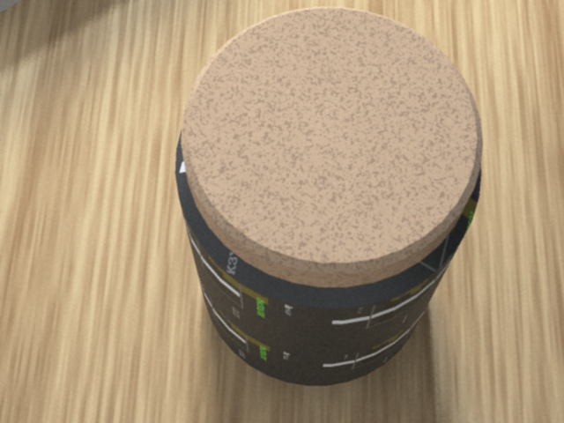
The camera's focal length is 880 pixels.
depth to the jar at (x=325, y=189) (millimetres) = 225
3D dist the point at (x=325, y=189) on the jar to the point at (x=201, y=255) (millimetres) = 47
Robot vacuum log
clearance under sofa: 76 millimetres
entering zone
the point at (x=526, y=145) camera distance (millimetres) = 369
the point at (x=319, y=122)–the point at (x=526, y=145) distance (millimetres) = 165
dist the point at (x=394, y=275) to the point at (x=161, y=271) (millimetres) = 137
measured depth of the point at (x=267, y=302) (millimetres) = 241
